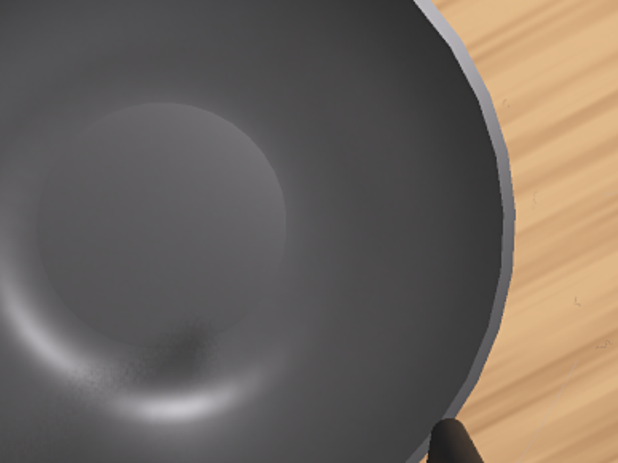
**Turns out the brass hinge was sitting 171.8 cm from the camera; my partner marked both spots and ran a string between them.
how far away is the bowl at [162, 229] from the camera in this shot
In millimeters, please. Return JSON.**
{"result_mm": 258}

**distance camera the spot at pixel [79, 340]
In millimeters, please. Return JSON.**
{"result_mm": 259}

